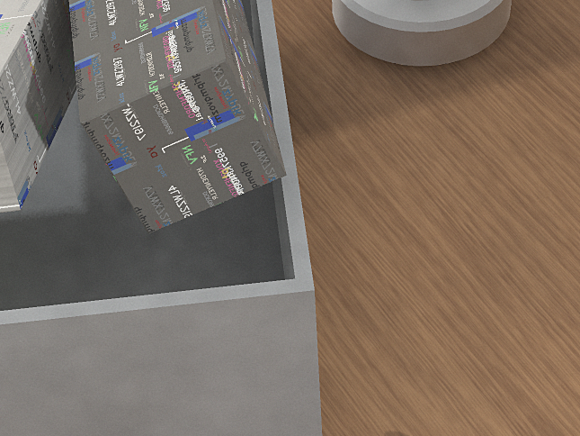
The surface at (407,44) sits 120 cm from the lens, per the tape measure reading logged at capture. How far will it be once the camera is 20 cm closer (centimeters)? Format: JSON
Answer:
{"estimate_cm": 100}
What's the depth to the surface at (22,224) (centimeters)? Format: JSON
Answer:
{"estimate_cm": 112.6}
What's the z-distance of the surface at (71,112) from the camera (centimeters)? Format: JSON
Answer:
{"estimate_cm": 119.9}
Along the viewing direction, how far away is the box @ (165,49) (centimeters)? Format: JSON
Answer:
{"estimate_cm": 89.4}
